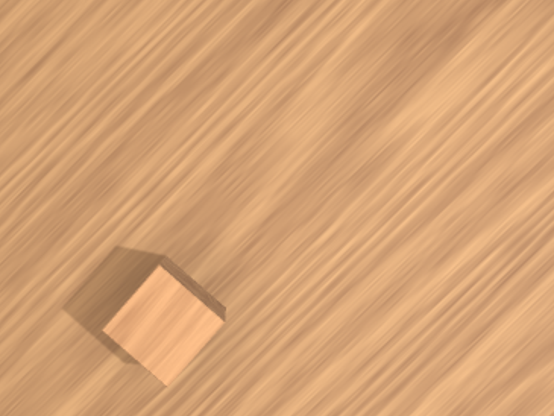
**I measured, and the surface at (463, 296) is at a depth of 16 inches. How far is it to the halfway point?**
8 inches

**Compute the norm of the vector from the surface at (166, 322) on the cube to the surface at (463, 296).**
around 6.4 inches

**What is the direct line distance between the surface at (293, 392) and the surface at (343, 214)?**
around 4 inches

